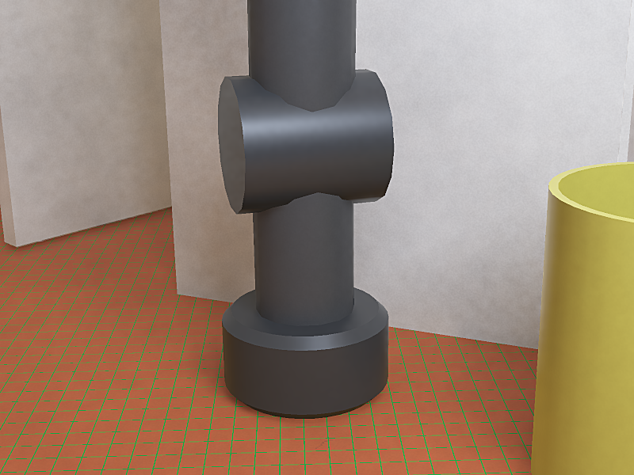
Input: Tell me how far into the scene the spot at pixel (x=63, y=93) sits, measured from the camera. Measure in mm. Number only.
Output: 576
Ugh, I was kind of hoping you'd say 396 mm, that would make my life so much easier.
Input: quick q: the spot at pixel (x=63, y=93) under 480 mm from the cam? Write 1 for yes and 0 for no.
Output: 0
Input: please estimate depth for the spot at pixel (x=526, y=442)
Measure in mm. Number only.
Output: 353
